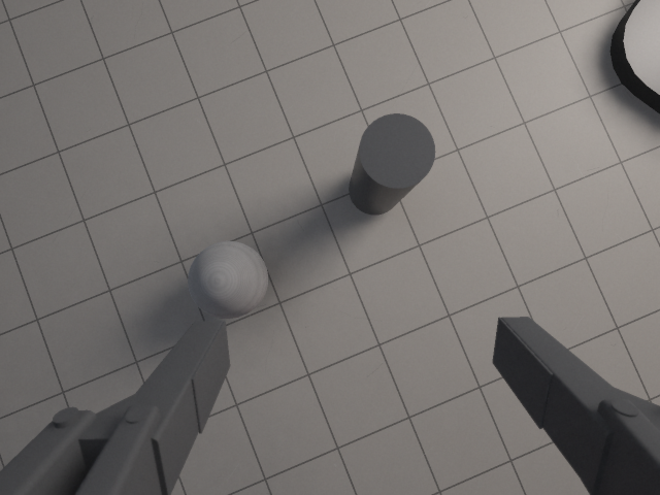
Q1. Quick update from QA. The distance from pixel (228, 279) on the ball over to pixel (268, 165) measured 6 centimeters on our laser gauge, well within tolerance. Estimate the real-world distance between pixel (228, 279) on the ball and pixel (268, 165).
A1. 6 centimeters

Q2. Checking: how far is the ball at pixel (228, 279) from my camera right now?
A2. roughly 13.3 centimeters

